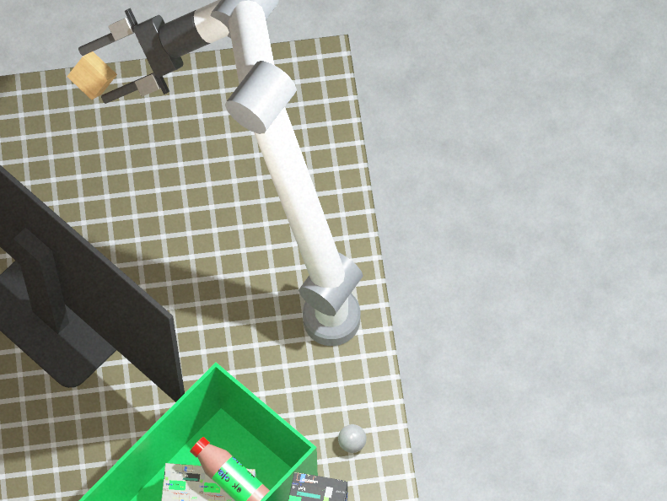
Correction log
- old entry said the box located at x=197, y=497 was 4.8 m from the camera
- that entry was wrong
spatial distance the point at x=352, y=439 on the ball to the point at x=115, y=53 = 1.6 m
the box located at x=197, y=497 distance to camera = 4.22 m
